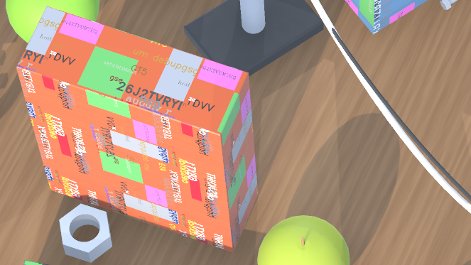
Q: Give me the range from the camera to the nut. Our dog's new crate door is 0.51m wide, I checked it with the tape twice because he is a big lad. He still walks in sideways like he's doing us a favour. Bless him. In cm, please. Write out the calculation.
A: Physical size ~ 3.8 cm
Edges: (62, 237), (109, 229)
Apparent size = sqrt((109 - 62)**2 + (237 - 229)**2) = 48 px
Focal length ~ 2150 px
Distance = focal length * physical size / apparent size = 2150 * 3.8 / 48 = 170.2 cm
